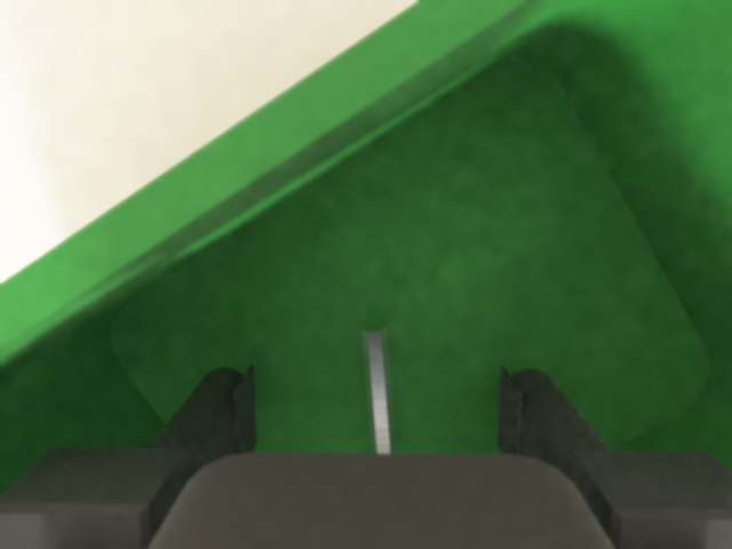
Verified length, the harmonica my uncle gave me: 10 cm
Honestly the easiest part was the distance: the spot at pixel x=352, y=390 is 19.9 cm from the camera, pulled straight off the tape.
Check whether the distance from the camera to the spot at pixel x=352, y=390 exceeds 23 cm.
no
